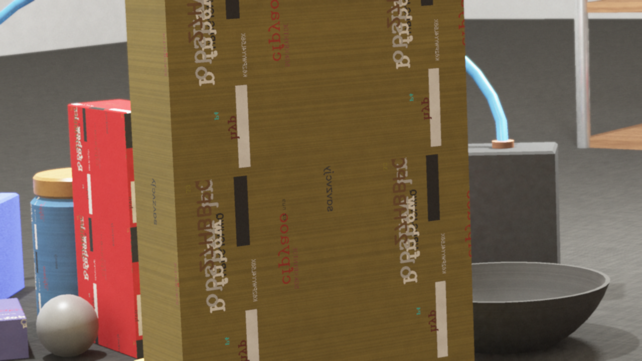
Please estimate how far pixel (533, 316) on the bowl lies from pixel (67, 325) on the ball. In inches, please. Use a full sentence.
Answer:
The direct distance between pixel (533, 316) on the bowl and pixel (67, 325) on the ball works out to 12.4 inches.
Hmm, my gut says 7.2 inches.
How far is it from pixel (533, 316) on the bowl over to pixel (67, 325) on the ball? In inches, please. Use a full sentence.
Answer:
The straight-line distance between pixel (533, 316) on the bowl and pixel (67, 325) on the ball is 12.4 inches.
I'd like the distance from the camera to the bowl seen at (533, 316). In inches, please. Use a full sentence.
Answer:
The z-distance from the camera to the bowl seen at (533, 316) is 50 inches.
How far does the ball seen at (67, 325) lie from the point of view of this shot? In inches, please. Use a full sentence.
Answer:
The z-distance from the camera to the ball seen at (67, 325) is 52.3 inches.
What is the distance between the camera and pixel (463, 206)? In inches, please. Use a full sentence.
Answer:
Relative to the camera, pixel (463, 206) sits at a depth of 45.3 inches.
